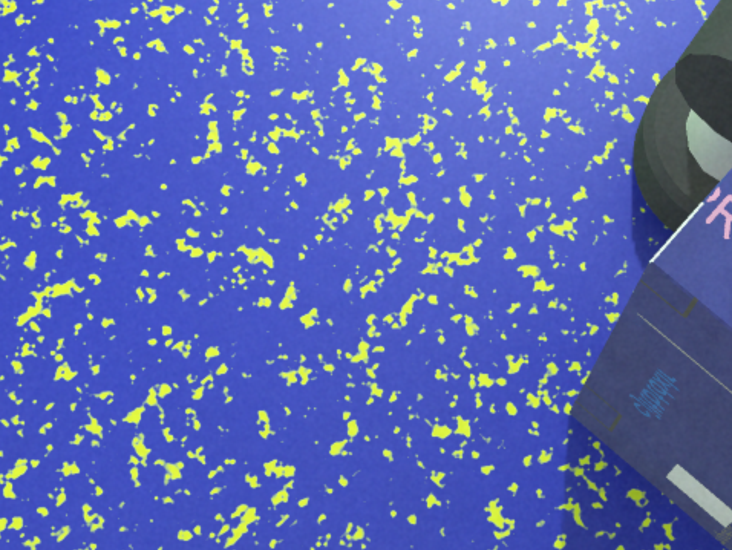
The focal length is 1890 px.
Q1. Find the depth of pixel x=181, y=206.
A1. 770 mm, roughly.

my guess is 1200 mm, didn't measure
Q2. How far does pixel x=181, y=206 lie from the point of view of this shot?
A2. Around 770 mm.

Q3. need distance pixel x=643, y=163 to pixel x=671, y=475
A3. They're about 128 mm apart.

